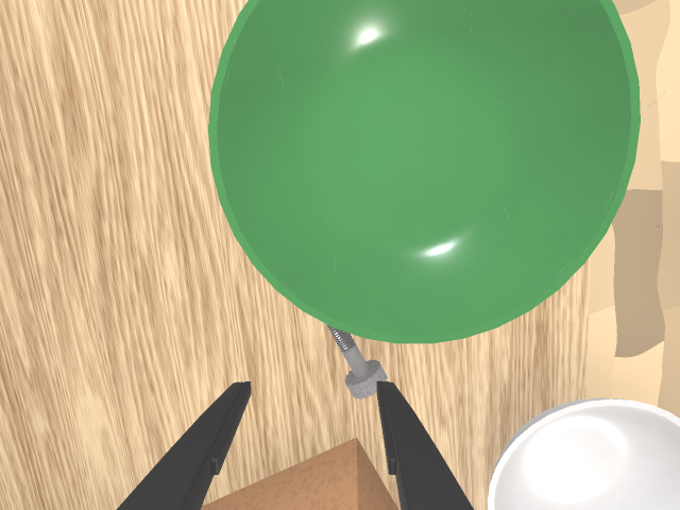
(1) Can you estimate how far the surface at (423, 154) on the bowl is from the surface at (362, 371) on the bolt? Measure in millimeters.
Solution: ~102 mm.
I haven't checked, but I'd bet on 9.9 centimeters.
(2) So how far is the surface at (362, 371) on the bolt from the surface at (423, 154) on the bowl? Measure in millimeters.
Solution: ~102 mm.
